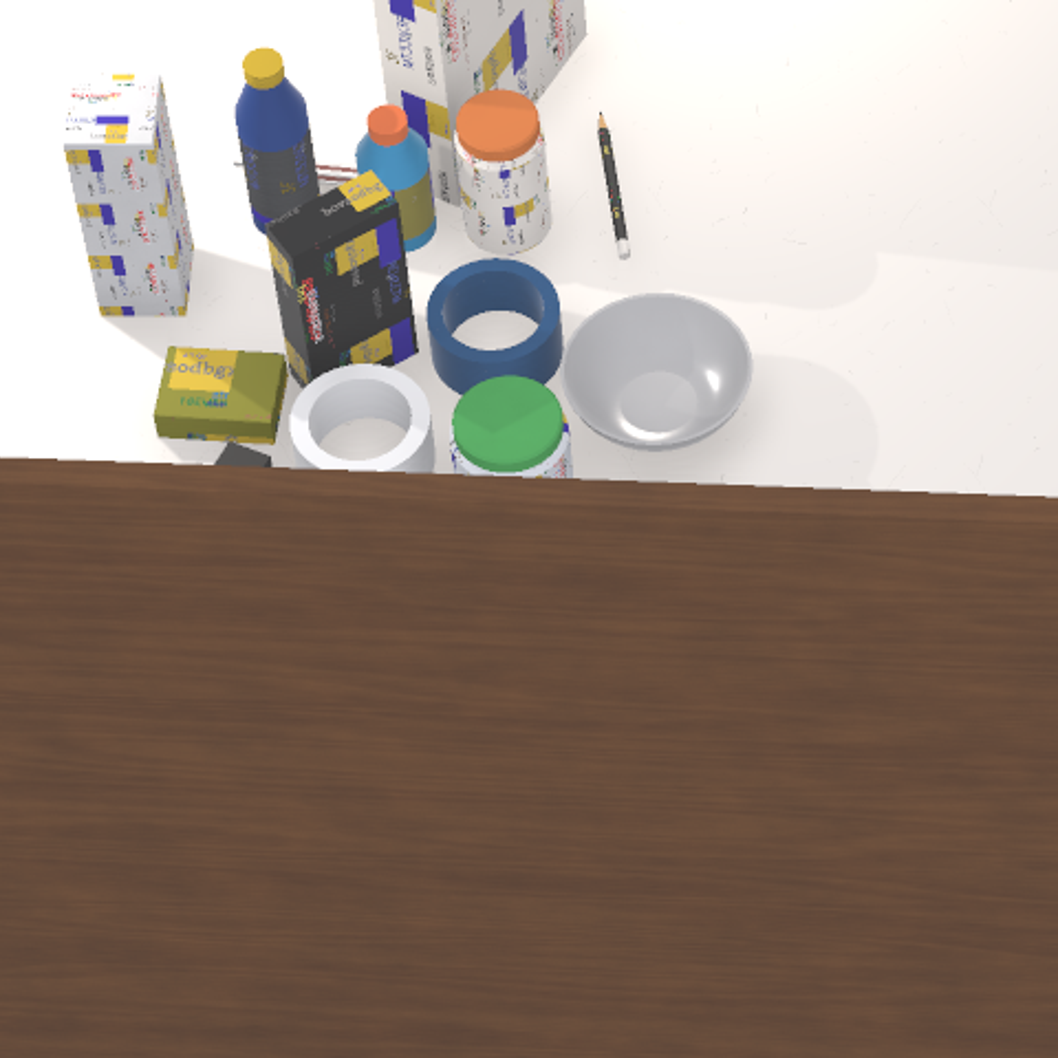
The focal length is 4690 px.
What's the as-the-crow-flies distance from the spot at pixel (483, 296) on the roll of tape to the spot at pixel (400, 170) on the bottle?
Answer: roughly 0.11m
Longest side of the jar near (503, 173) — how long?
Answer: roughly 0.13m
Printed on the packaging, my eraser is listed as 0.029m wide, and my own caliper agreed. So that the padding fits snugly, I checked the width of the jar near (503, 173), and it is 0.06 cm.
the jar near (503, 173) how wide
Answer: It looks closer to 0.06m, so I'd double-check that 0.06 cm.
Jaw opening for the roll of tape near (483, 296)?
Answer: roughly 0.1m
